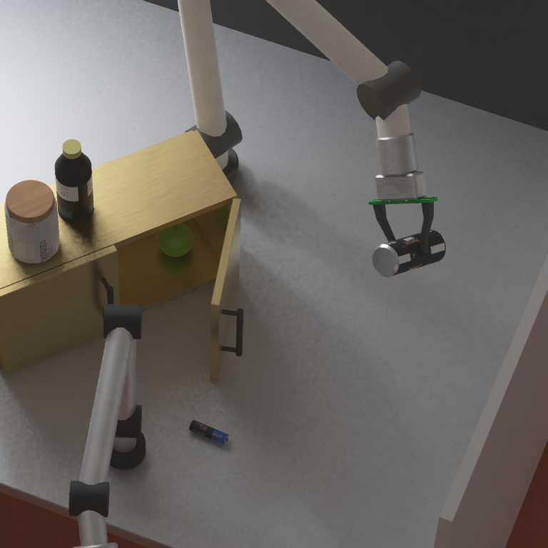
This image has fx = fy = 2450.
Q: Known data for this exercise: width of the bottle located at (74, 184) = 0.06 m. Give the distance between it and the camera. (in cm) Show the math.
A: True size = 6.0 cm (your figure)
Opposite edges: (55, 182), (92, 180)
Apparent size = sqrt((92 - 55)**2 + (182 - 180)**2) = 37 px
Depth = focal length * true size / apparent size = 2450 * 6.0 / 37 = 397.3 cm
